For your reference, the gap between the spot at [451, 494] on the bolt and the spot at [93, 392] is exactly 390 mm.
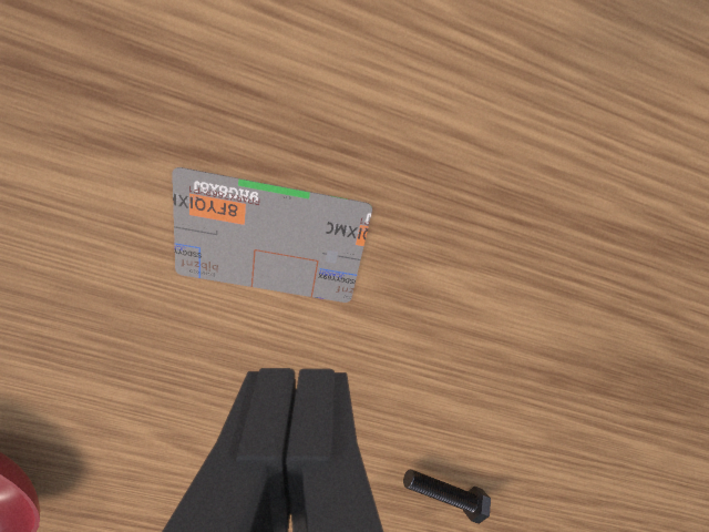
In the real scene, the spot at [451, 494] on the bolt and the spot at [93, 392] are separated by 390 mm, point to point.
